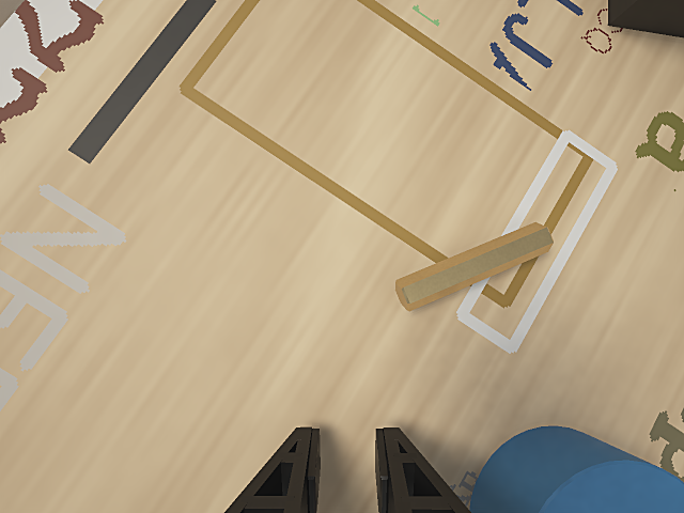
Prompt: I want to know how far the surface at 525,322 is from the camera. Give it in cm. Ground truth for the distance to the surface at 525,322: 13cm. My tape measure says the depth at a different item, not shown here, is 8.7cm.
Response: 13

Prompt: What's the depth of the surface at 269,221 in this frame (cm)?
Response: 12.4

